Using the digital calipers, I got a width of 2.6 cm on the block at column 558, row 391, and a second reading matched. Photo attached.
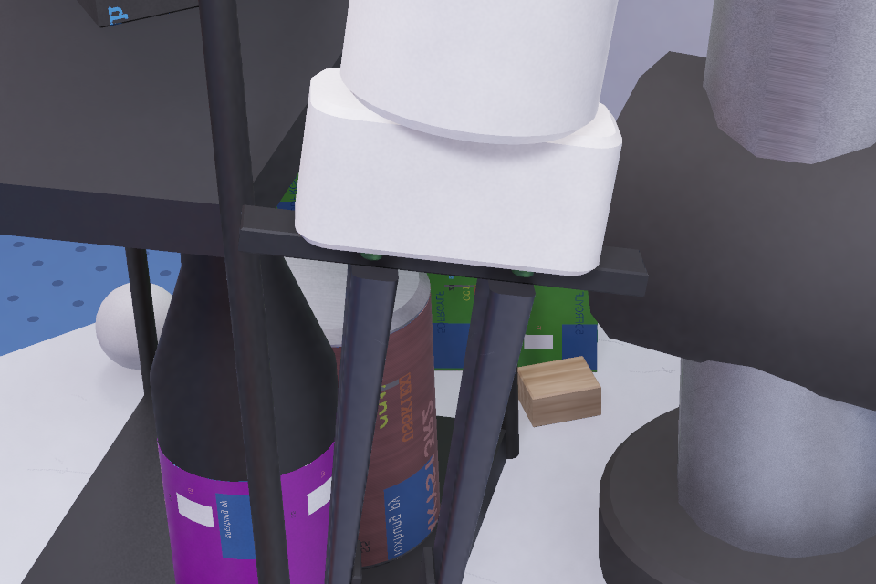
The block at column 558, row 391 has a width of 2.6 cm.
